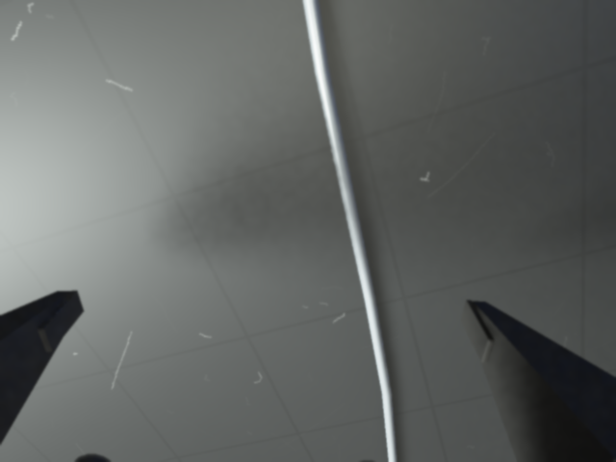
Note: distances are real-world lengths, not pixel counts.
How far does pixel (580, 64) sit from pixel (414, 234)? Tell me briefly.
Roughly 5.9 cm.
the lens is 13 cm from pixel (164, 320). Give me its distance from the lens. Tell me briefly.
13 cm.
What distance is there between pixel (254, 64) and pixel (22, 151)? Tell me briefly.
I get 6.7 cm.
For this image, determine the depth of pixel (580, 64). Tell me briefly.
That's 9.2 cm.
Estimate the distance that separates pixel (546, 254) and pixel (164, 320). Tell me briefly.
It comes to 12.4 cm.
